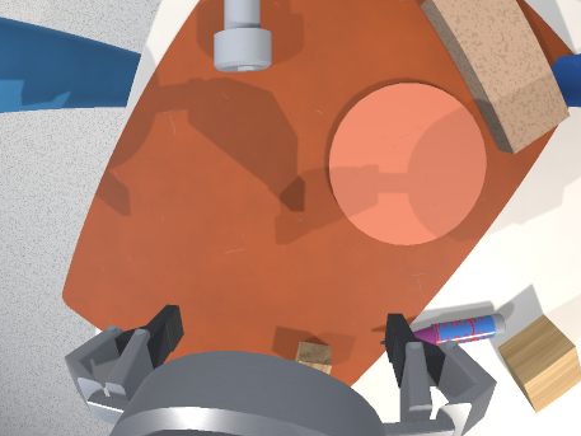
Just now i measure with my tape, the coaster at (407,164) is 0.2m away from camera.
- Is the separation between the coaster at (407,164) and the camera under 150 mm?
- No.
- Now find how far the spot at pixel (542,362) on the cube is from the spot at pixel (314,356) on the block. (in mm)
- 170 mm
